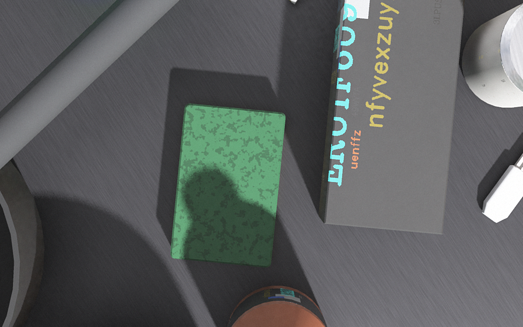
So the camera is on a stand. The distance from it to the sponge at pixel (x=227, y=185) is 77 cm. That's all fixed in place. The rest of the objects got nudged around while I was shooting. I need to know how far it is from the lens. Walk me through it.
Distance from the camera = 77.0 cm (given)
No estimate is needed, so the answer is 77.0 cm.
